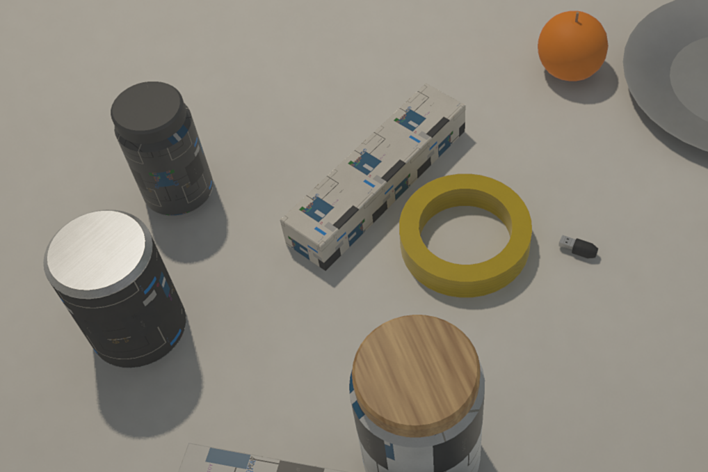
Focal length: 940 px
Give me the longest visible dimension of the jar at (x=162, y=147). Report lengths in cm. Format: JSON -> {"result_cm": 11.4}
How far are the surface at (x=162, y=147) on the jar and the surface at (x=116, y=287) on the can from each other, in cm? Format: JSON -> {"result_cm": 14}
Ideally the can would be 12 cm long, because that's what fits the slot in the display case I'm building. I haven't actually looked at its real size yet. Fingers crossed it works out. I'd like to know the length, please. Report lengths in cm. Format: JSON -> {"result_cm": 12.4}
